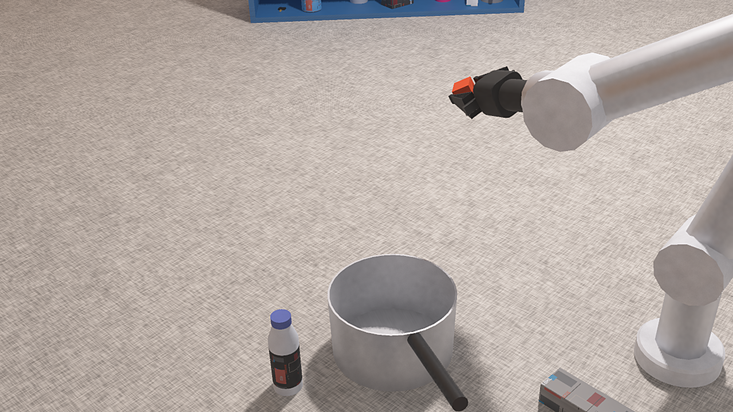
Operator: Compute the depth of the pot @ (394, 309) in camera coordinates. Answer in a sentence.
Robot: The depth is 135.2cm.
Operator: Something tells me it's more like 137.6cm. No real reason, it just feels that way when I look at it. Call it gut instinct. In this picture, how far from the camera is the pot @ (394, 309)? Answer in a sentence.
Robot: It's about 135.2cm away.
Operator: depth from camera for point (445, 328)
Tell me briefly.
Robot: Somewhere near 117.7cm.
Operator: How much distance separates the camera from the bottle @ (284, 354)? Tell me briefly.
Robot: Estimated at 114.9cm.
